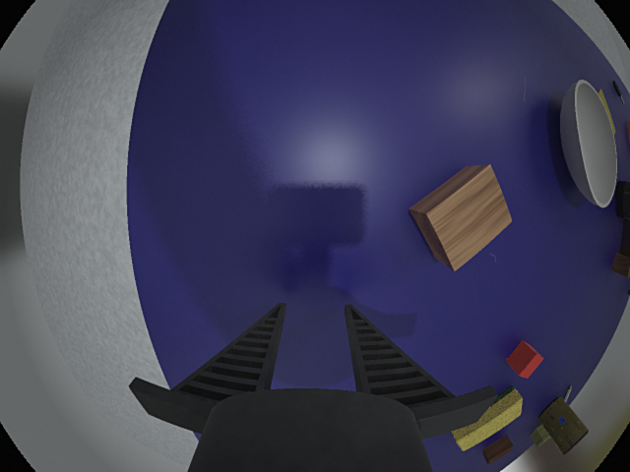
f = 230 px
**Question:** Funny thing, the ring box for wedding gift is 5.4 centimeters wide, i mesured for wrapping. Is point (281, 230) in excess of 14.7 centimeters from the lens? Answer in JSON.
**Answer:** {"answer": false}

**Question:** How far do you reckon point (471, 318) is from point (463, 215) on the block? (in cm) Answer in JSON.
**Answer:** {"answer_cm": 9.1}

